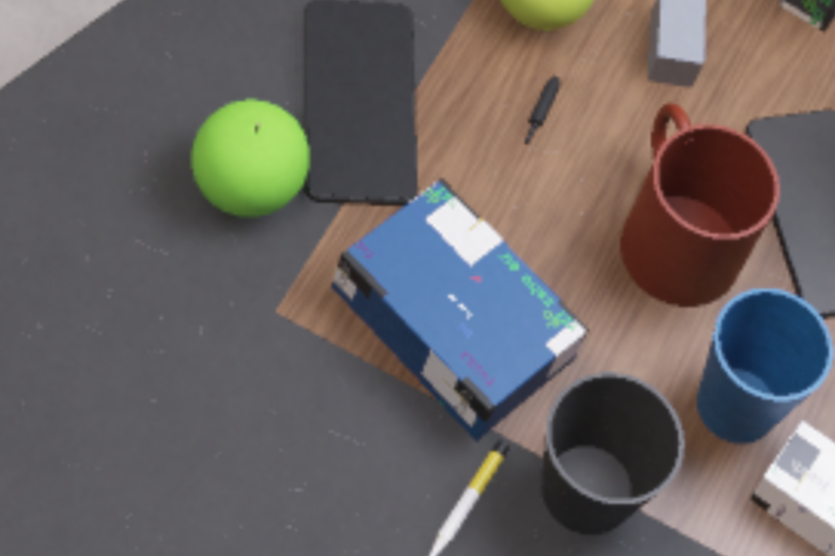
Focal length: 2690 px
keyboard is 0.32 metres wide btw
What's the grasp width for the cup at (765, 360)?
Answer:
Roughly 0.1 metres.
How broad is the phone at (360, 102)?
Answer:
Roughly 0.07 metres.
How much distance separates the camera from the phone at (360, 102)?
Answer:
Roughly 1.82 metres.
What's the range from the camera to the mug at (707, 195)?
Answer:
Roughly 1.82 metres.
